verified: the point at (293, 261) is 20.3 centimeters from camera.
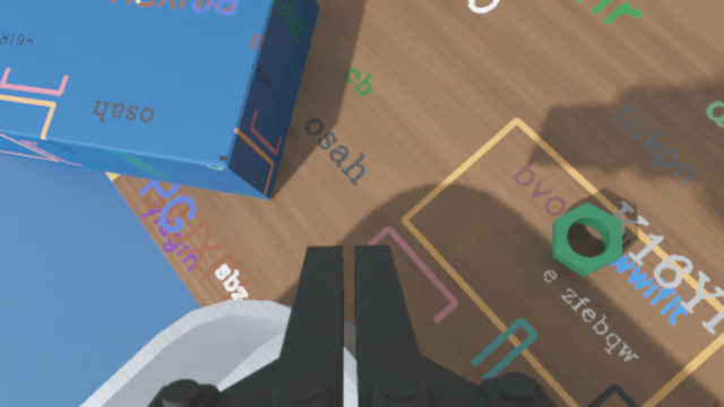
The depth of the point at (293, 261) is 20.3 centimeters.
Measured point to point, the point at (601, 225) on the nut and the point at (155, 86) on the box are 14.9 centimeters apart.
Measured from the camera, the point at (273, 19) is 18.8 centimeters away.
